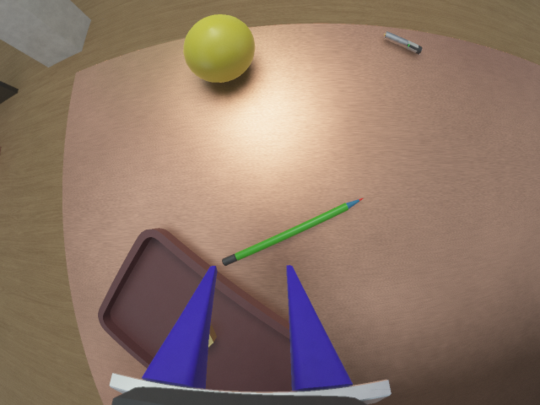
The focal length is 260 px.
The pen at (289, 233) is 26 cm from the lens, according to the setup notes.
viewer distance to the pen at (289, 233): 26 cm.
